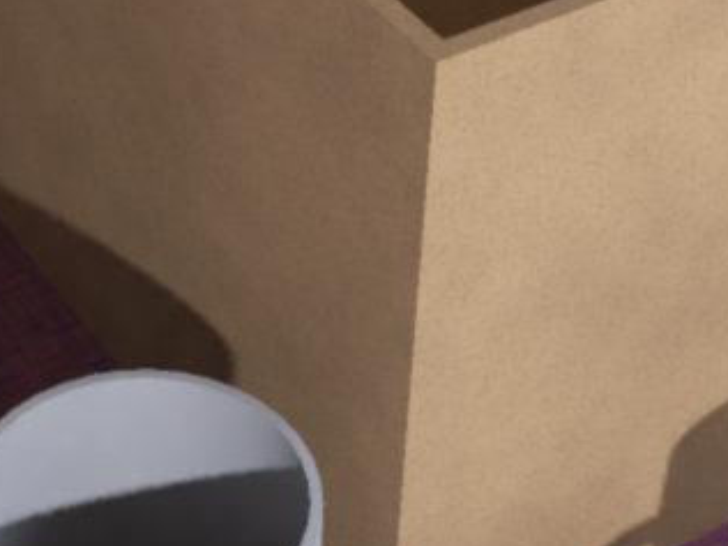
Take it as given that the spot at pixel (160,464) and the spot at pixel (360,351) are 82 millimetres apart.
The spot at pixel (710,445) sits 806 millimetres from the camera.
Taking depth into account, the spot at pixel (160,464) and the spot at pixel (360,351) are 82 millimetres apart.
